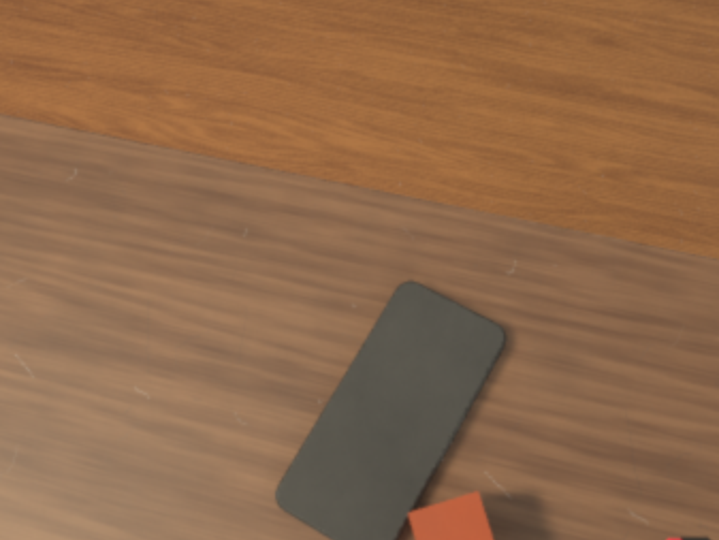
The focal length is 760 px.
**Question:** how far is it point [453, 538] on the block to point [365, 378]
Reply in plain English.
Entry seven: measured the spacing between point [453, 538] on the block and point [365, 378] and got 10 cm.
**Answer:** I get 10 cm.

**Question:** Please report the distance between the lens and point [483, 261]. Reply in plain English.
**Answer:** That's 43.4 cm.

